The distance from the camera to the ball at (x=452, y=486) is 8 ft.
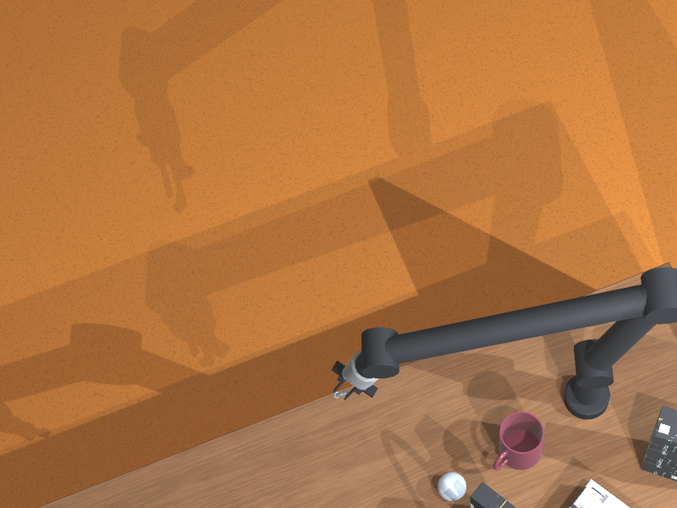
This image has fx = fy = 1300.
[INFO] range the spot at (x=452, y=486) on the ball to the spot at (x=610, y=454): 1 ft
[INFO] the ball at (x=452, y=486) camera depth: 8 ft
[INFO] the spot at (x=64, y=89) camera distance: 12 ft
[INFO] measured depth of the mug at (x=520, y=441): 8 ft
